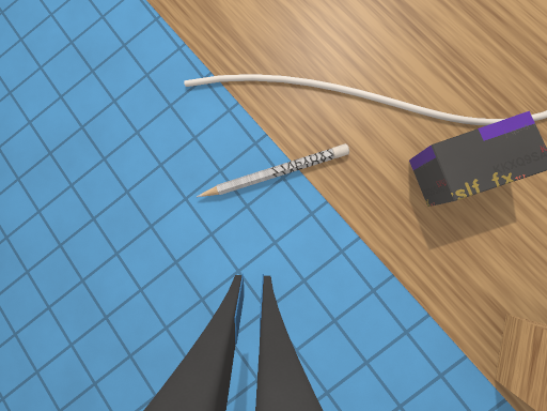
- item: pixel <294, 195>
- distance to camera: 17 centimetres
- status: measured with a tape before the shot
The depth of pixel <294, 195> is 17 centimetres.
